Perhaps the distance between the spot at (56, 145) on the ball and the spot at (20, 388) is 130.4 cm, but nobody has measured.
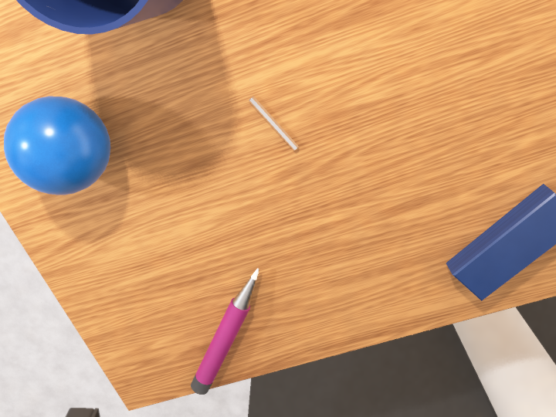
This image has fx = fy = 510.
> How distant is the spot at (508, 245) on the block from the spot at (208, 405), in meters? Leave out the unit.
1.438
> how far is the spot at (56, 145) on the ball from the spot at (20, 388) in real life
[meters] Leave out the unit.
1.585
